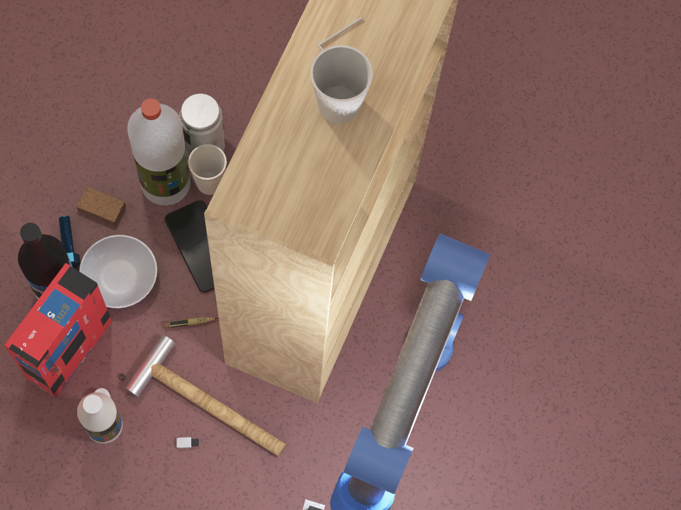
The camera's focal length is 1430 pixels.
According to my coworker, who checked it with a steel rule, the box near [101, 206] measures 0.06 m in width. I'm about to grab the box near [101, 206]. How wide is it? 0.06 m
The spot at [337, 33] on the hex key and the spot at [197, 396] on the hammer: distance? Straight line: 1.03 m.
